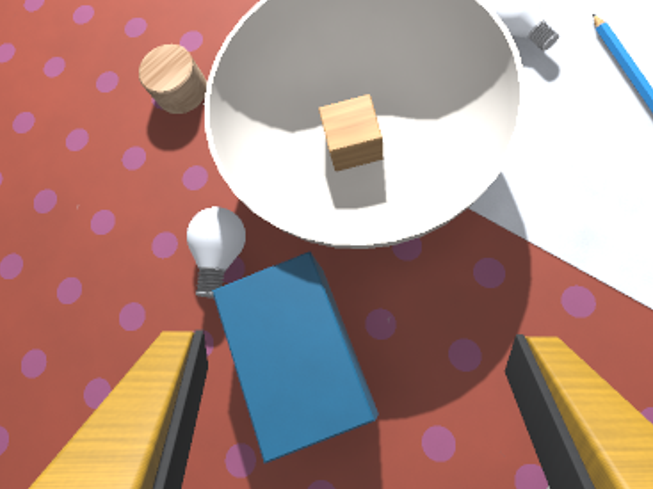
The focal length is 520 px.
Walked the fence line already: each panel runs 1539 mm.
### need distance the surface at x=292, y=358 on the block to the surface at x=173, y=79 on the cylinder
They're about 212 mm apart.

